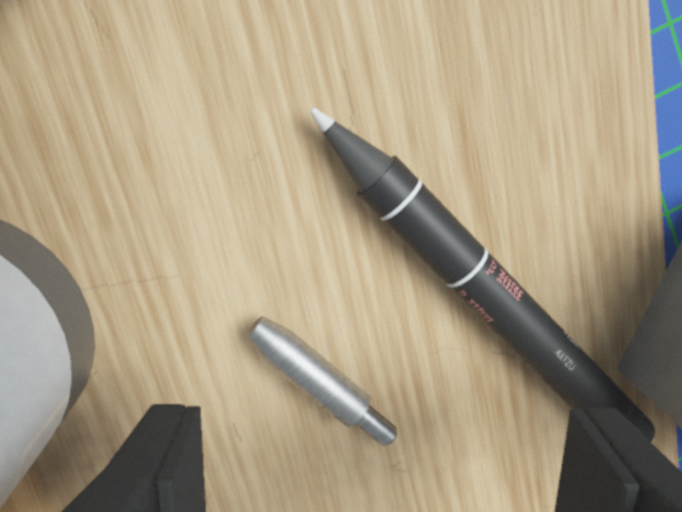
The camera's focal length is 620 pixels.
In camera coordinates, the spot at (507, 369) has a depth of 0.146 m.
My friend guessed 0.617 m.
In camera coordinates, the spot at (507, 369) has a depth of 0.146 m.
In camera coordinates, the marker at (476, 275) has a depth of 0.127 m.
